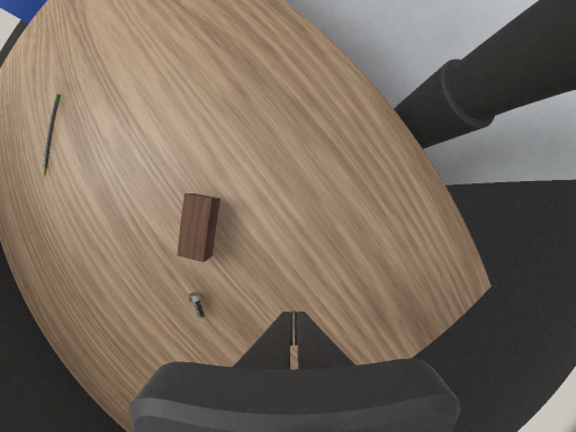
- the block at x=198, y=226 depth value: 21.3 centimeters
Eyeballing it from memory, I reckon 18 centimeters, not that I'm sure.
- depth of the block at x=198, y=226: 21.3 centimeters
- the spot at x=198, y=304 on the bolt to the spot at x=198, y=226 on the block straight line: 8.9 centimeters
